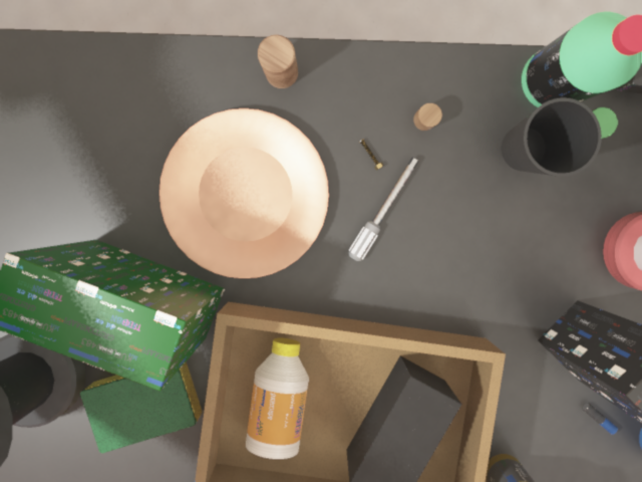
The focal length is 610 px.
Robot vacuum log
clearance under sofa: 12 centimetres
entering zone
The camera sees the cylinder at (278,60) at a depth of 60.4 centimetres.
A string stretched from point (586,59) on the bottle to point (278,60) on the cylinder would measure 28.5 centimetres.
